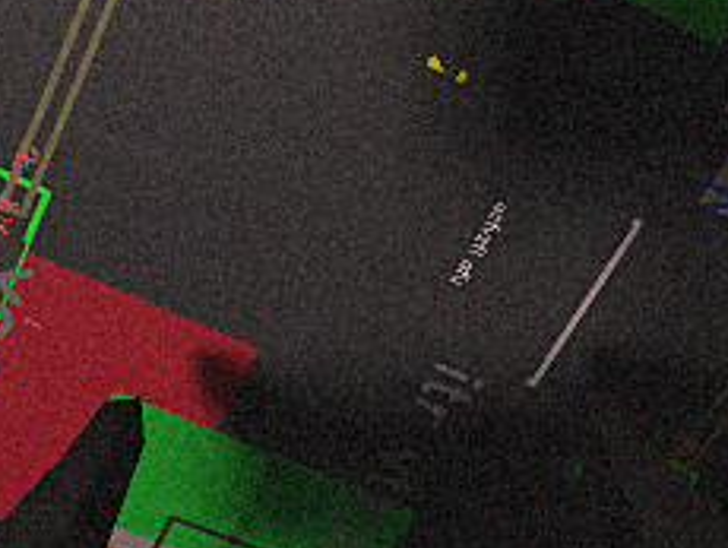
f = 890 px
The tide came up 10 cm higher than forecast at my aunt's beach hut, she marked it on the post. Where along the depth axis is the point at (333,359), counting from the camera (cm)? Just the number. 16.5
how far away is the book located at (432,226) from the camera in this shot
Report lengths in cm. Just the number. 15.3
